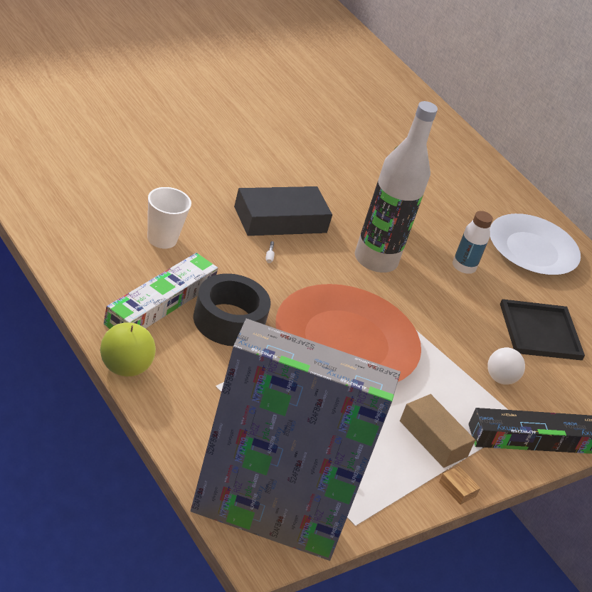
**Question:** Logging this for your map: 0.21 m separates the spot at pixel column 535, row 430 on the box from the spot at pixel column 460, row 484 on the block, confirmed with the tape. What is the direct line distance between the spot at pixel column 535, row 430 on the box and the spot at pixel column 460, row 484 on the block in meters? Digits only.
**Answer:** 0.21

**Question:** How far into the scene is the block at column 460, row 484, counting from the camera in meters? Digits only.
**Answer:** 2.27

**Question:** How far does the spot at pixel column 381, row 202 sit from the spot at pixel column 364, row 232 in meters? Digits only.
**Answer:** 0.1

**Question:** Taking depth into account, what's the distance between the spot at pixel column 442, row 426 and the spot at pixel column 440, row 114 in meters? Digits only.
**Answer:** 1.18

